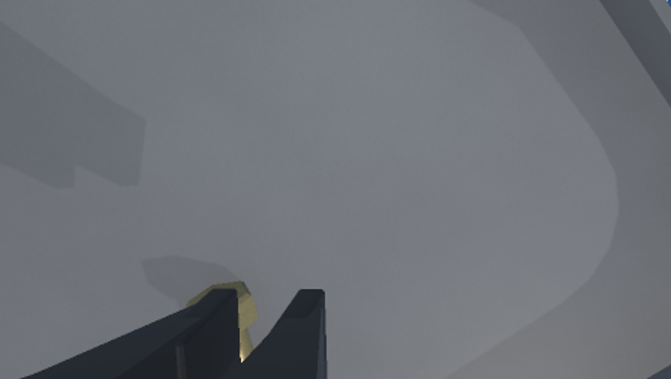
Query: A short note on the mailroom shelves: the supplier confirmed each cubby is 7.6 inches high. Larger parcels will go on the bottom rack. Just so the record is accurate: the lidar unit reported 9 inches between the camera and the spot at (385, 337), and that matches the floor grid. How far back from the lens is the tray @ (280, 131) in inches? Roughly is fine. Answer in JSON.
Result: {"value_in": 8}
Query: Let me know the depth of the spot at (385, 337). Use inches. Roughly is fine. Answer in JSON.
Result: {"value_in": 9}
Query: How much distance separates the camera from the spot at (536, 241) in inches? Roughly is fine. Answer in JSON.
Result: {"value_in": 8}
